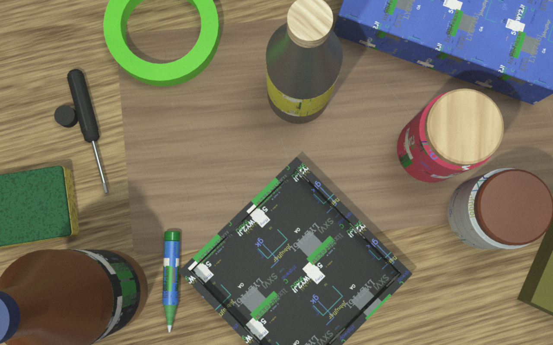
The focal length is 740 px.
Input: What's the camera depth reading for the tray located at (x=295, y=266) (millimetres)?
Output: 694 mm
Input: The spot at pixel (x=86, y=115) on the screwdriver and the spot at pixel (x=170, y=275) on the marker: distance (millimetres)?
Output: 170 mm
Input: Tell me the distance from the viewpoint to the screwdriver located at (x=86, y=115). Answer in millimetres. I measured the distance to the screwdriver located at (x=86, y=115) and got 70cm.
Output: 700 mm
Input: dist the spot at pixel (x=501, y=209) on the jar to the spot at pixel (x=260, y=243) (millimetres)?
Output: 222 mm
